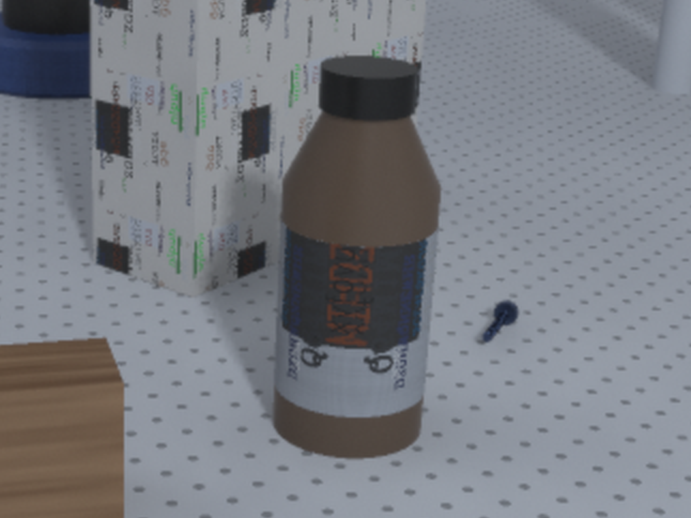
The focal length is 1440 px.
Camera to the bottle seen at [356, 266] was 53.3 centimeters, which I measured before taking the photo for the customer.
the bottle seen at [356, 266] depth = 53.3 centimeters.
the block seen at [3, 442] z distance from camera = 47.7 centimeters.
